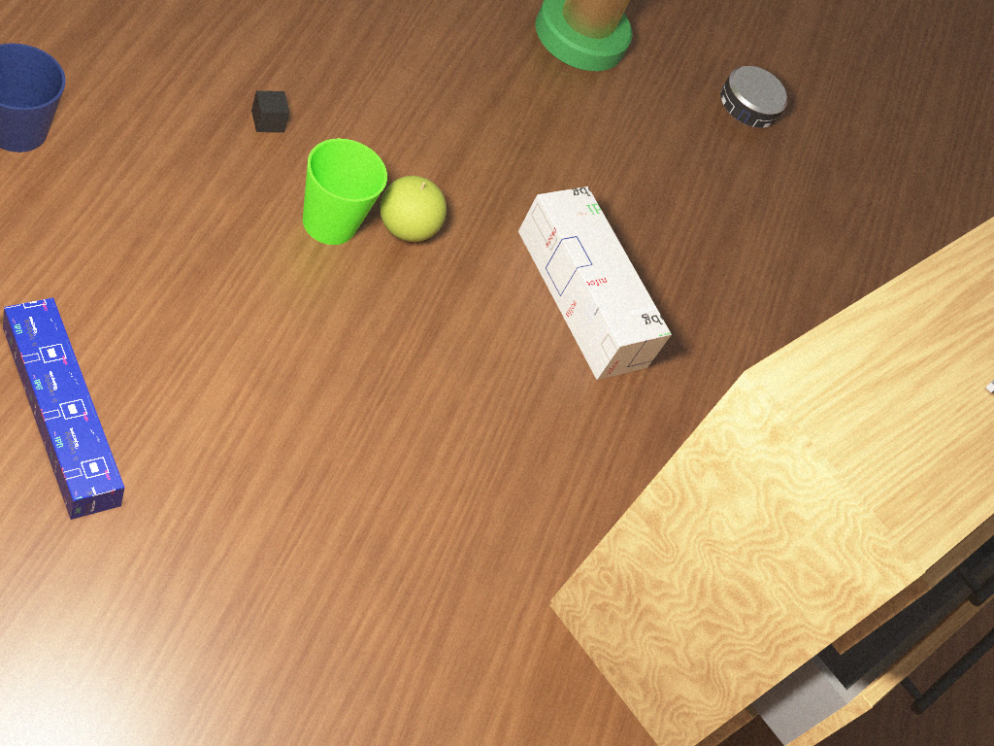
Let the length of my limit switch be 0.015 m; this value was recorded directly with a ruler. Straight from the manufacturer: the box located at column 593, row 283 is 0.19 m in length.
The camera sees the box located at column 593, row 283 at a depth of 1.27 m.
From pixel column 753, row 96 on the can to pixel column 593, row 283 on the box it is 0.4 m.
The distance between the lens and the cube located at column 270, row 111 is 1.3 m.
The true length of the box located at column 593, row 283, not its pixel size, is 0.19 m.
